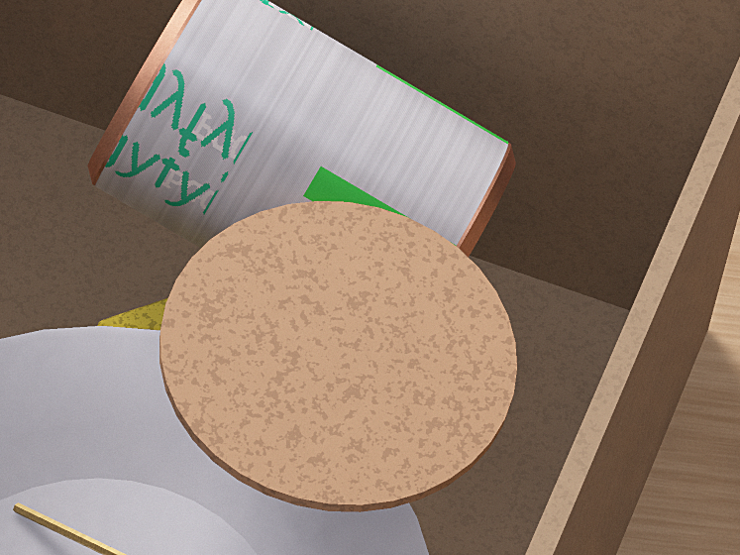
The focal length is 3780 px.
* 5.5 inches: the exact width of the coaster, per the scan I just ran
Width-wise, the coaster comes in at 5.5 inches.
